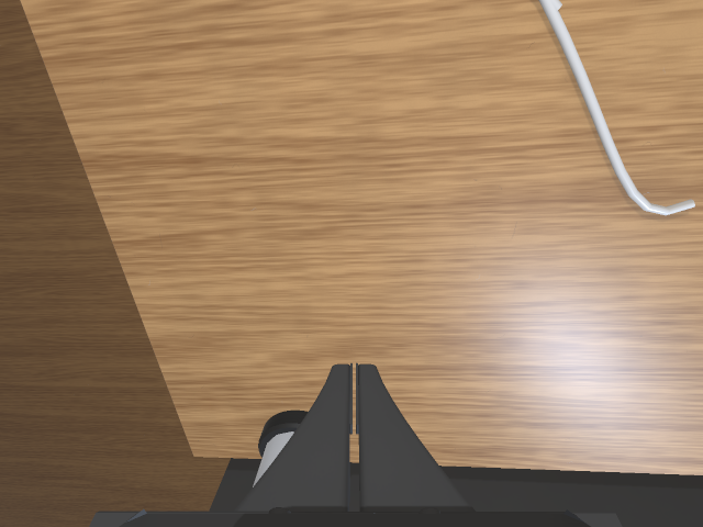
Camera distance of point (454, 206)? 29 centimetres
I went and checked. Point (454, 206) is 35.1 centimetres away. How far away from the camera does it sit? 35.1 centimetres
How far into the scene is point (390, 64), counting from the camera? 30.3 centimetres
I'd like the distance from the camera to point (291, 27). 29.8 centimetres
